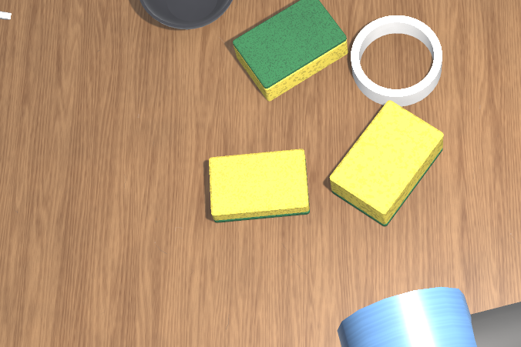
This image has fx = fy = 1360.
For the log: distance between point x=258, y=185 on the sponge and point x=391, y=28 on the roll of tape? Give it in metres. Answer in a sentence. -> The vector from point x=258, y=185 on the sponge to point x=391, y=28 on the roll of tape has a length of 0.22 m.
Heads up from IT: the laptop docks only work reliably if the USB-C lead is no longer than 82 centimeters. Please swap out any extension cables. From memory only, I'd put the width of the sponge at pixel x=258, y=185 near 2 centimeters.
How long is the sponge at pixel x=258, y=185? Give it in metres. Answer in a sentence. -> The overall length of the sponge at pixel x=258, y=185 works out to 0.09 m.
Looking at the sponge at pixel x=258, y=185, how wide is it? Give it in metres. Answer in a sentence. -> The span of the sponge at pixel x=258, y=185 from edge to edge is 0.07 m.
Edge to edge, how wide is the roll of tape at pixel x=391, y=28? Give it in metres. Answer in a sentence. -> In reality, the roll of tape at pixel x=391, y=28 is 0.09 m wide.
